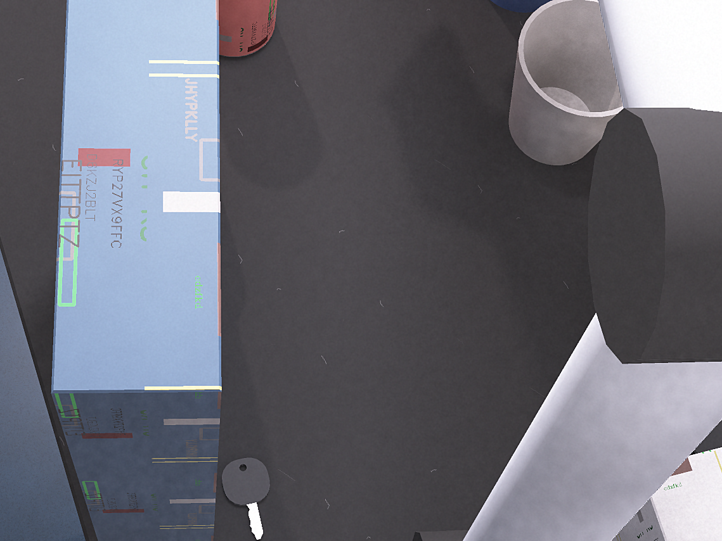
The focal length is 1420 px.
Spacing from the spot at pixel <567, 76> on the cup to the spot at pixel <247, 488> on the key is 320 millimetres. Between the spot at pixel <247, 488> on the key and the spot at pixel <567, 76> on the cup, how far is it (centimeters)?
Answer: 32 cm.
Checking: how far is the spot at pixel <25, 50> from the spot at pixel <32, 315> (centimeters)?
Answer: Roughly 17.2 cm.
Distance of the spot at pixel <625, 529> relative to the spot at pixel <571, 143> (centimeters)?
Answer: Roughly 25.2 cm.
